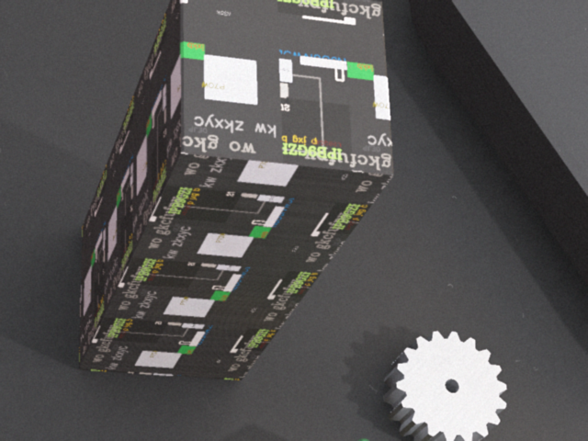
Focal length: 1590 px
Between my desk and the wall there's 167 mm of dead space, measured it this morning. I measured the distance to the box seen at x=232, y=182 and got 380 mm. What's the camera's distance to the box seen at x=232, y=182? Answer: 380 mm
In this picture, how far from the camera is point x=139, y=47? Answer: 548 mm
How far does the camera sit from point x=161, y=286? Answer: 435 mm
